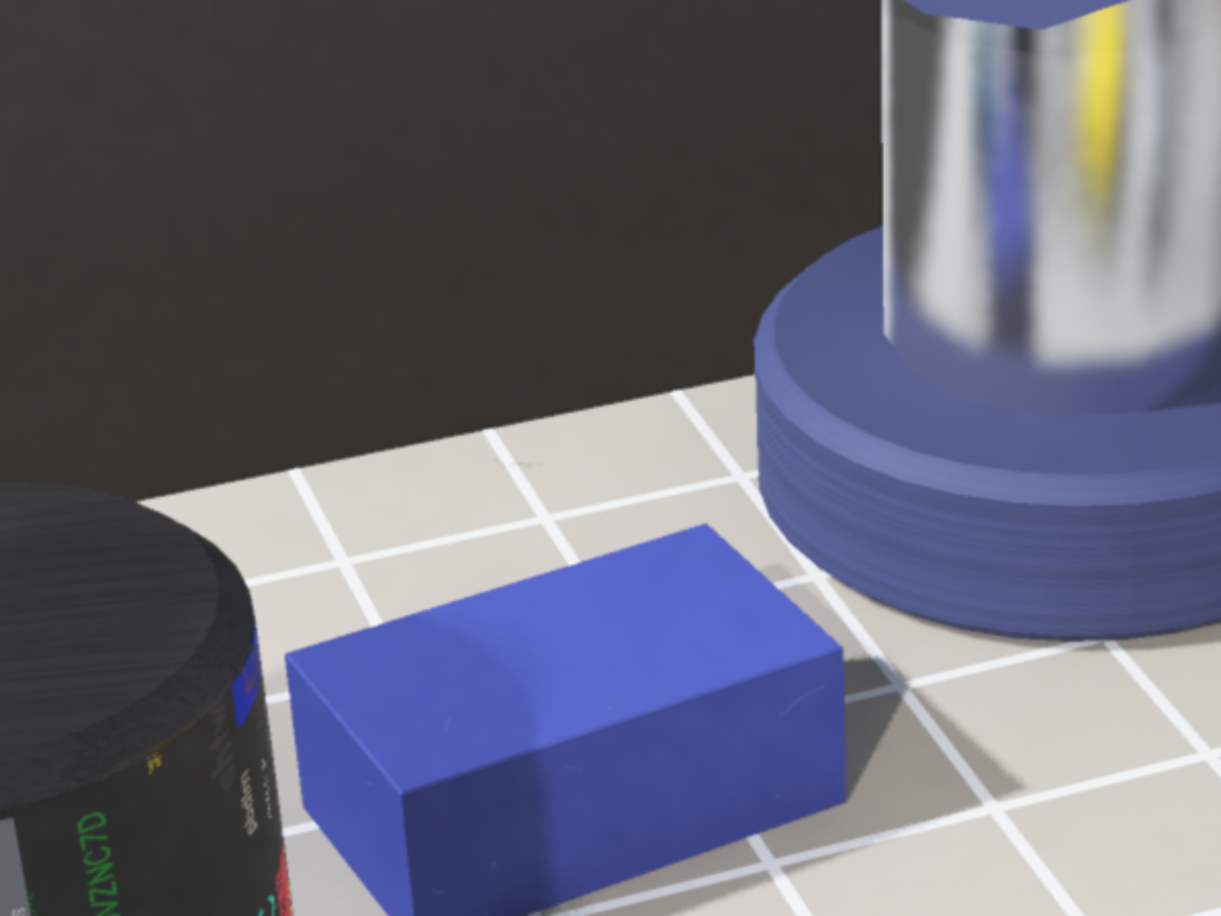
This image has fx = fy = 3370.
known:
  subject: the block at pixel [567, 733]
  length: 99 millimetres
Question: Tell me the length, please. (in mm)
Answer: No need to estimate: it's 99 millimetres.

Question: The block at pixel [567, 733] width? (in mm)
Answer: 59 millimetres

